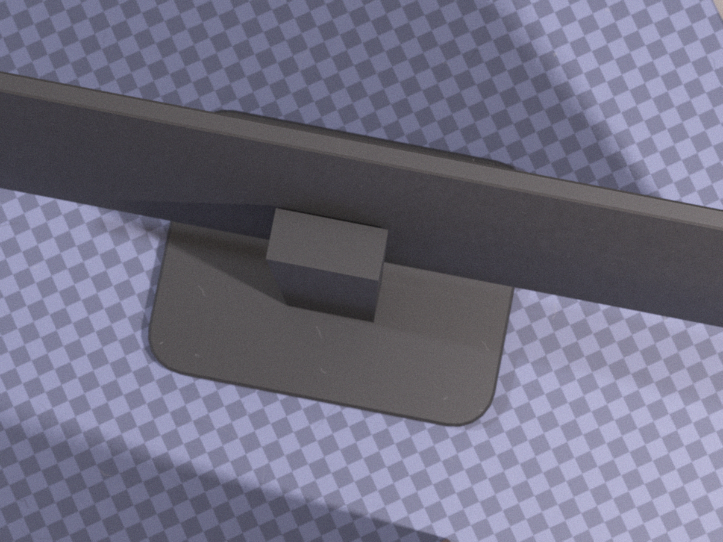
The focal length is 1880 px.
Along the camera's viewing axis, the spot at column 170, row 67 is 119.5 centimetres out.
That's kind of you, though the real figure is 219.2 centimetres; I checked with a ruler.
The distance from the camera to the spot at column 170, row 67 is 219.2 centimetres.
